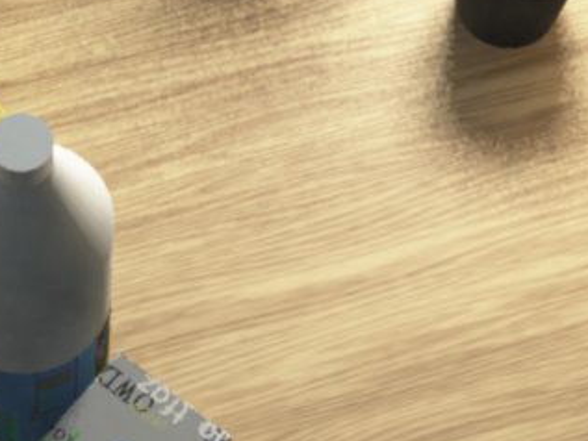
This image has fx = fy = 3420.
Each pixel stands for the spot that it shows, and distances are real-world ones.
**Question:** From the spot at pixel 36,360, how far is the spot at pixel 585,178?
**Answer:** Going straight from the spot at pixel 36,360 to the spot at pixel 585,178 covers 0.4 m.

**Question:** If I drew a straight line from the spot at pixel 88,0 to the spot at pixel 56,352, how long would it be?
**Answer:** Between the spot at pixel 88,0 and the spot at pixel 56,352, the distance is 0.34 m.

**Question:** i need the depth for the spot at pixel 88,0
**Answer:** Relative to the camera, the spot at pixel 88,0 sits at a depth of 1.94 m.

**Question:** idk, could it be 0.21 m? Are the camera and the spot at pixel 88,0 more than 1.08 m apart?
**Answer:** Yes.

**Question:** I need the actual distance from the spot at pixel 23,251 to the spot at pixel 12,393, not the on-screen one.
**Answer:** The segment joining the spot at pixel 23,251 and the spot at pixel 12,393 has a length of 0.13 m.

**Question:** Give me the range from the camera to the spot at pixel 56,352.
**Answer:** The distance from the camera to the spot at pixel 56,352 is 1.65 m.

